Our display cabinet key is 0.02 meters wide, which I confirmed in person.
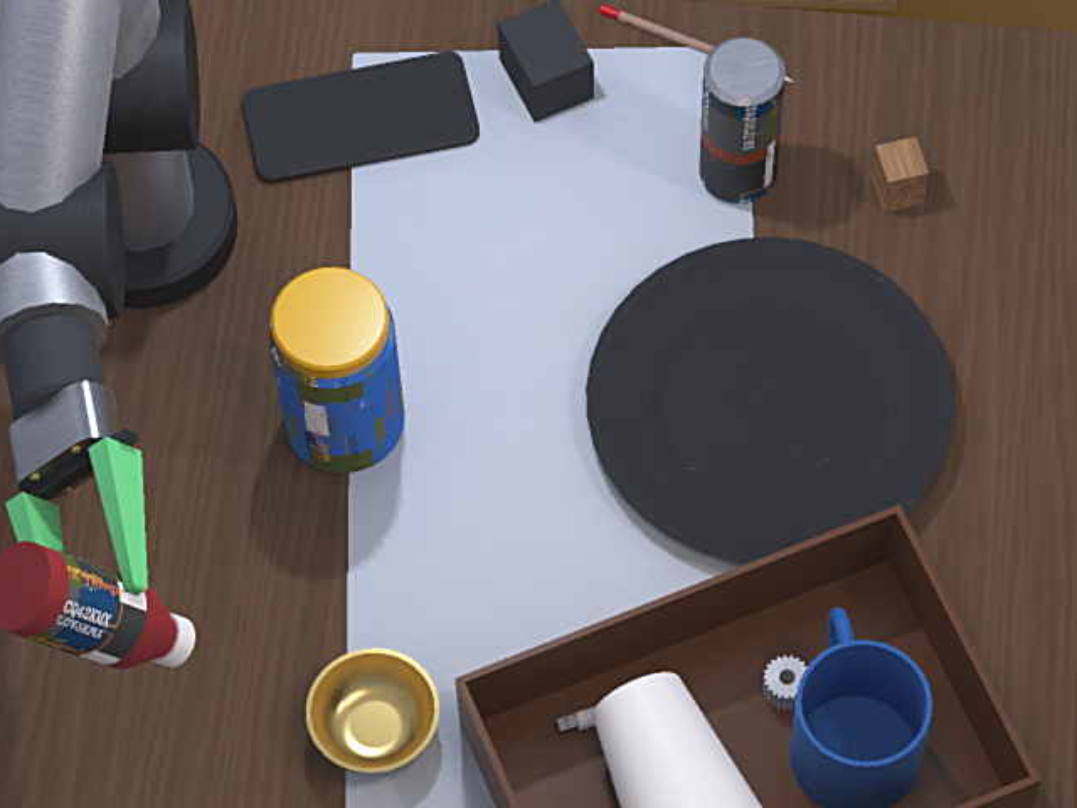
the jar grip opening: 0.08 meters
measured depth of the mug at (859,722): 2.22 meters
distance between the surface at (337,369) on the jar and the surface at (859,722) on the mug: 0.39 meters
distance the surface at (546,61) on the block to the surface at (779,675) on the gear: 0.46 meters
